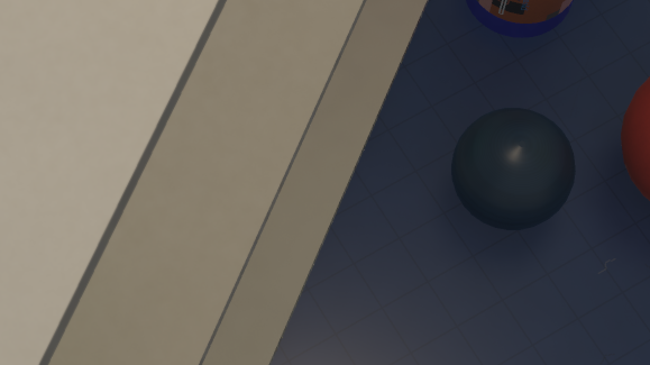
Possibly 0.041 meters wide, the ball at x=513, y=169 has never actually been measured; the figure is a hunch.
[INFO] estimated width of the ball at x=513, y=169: 0.055 meters.
